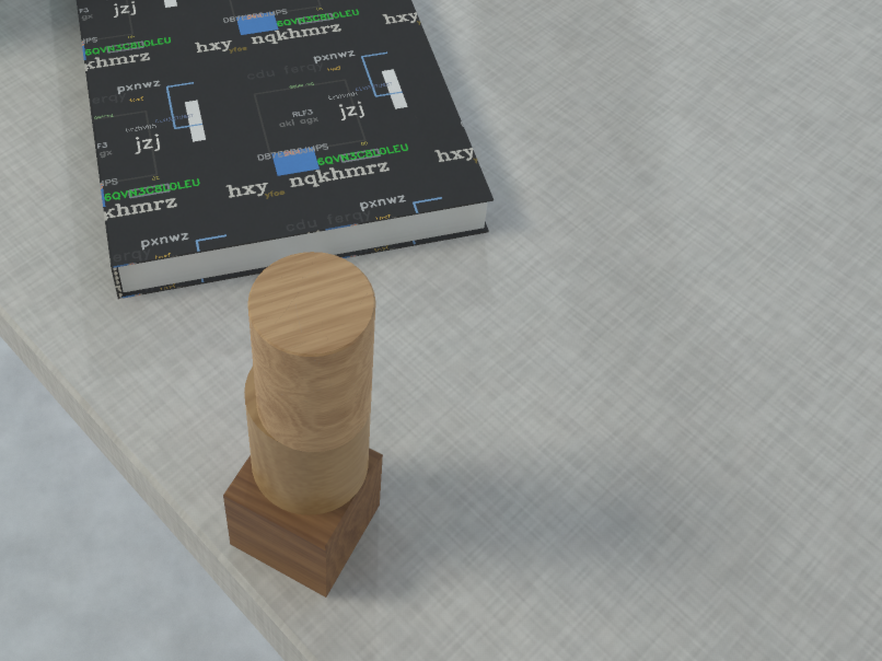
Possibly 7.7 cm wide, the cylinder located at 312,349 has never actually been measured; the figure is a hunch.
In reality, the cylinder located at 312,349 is 3.2 cm wide.
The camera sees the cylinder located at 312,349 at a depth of 30.6 cm.
